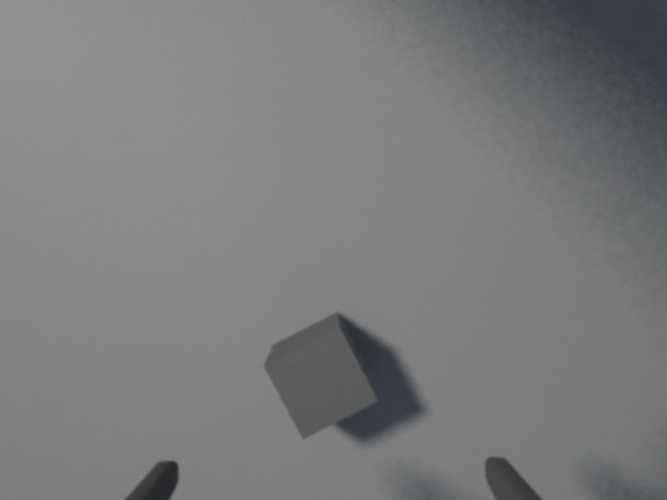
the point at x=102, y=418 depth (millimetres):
186
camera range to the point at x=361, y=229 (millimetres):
184
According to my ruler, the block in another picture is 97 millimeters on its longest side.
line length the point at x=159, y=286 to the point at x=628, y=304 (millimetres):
176
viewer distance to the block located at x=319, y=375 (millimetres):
159
